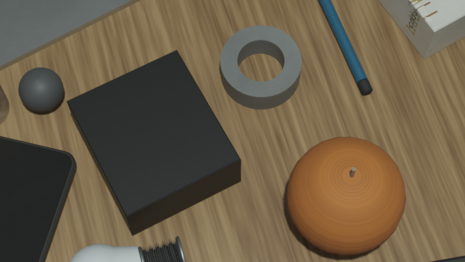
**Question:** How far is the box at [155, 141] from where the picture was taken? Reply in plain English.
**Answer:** Roughly 58.6 centimetres.

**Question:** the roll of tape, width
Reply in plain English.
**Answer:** Something like 5.4 centimetres.

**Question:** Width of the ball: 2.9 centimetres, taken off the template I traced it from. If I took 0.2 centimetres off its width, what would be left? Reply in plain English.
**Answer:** That comes to 2.7 centimetres.

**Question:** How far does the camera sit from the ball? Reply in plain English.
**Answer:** The depth is 60.5 centimetres.

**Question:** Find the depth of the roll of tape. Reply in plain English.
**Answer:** 63.6 centimetres from the camera.

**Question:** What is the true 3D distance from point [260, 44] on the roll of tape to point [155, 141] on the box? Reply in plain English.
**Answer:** I get 10.9 centimetres.

